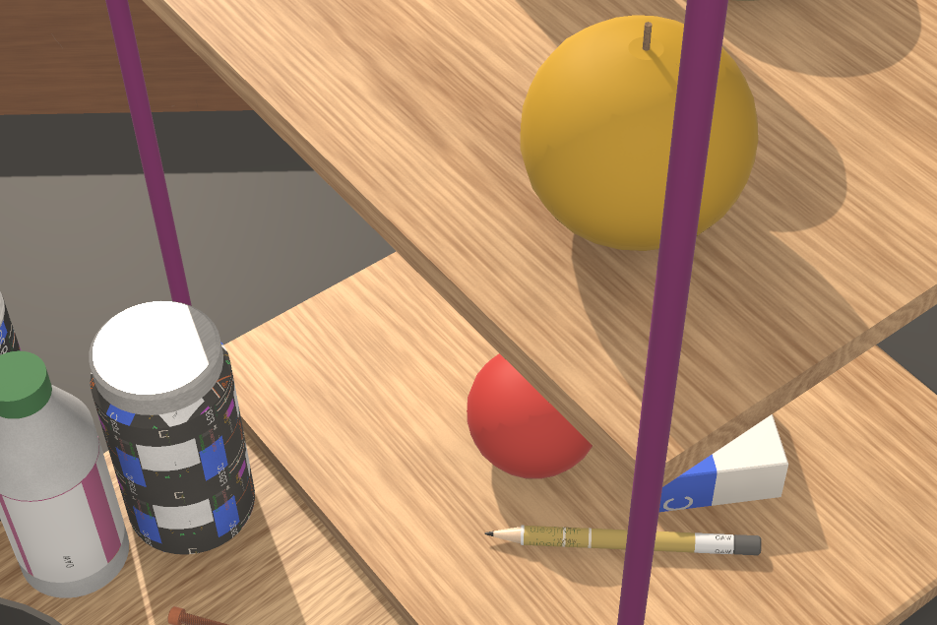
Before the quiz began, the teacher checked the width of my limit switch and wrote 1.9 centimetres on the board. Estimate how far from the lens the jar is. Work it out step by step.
True span ≈ 6.5 cm
Edge pixels: (106, 441), (239, 414)
Span in the image = √((239 - 106)² + (441 - 414)²) = 136 px
Focal length ≈ 1640 px
Depth = focal length × true span / span in the image = 1640 × 6.5 / 136 = 78.4 cm
